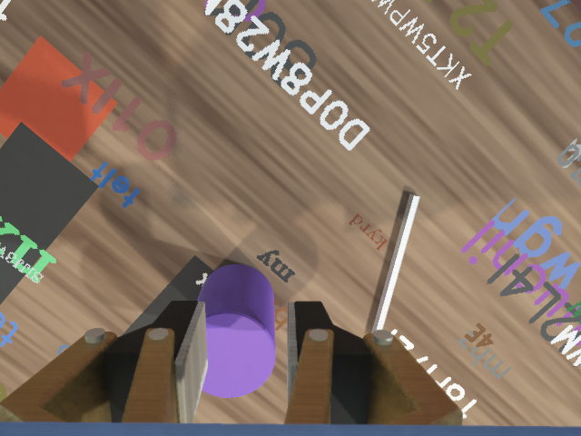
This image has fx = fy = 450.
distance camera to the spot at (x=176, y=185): 0.184 metres
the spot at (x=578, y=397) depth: 0.216 metres
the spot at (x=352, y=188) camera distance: 0.188 metres
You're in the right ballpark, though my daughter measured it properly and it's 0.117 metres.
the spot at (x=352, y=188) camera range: 0.117 metres
